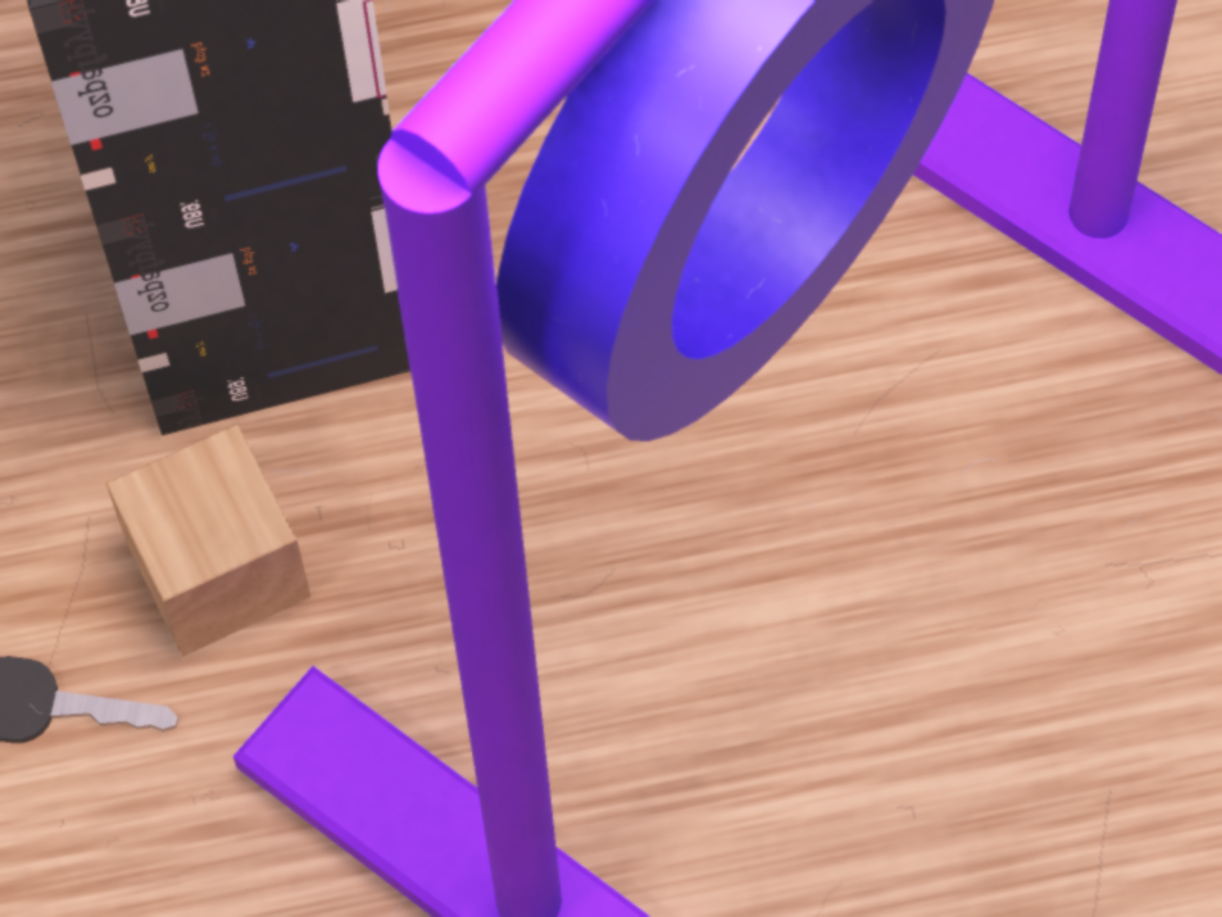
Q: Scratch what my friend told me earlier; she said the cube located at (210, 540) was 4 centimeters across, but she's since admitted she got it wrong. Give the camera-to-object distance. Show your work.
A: Actual size ≈ 3.7 cm
Edges: (140, 571), (279, 507)
Size in the image = √((279 − 140)² + (571 − 507)²) = 153 px
Focal length ≈ 3490 px
Depth = focal length × actual size ÷ size in the image = 3490 × 3.7 ÷ 153 = 84.4 cm
